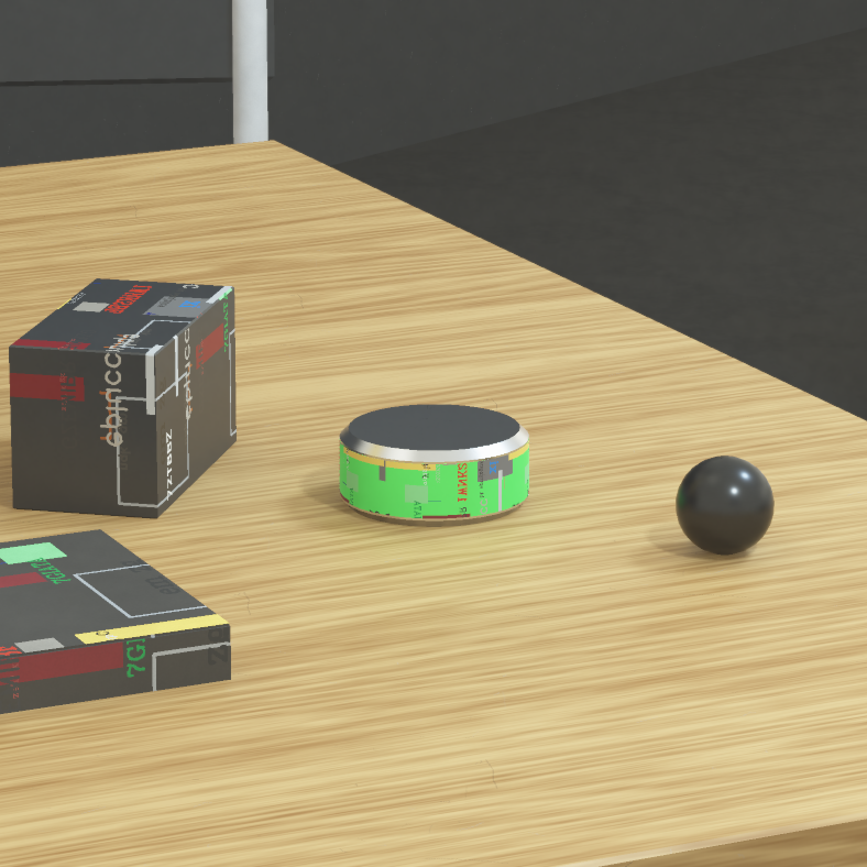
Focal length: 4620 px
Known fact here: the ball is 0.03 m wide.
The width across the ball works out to 0.03 m.
